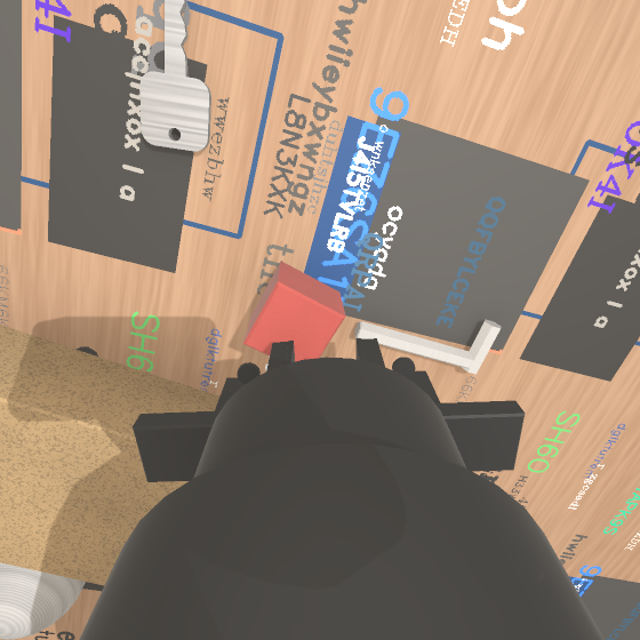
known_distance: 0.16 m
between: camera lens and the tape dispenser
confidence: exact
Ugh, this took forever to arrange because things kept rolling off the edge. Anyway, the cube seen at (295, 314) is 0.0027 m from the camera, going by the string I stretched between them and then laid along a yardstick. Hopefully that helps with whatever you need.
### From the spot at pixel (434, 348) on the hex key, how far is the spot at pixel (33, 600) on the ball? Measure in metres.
0.197 m.

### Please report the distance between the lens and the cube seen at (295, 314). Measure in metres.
0.0027 m can't be right. It looks like about 0.141 m.

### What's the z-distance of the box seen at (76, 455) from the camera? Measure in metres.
0.146 m.

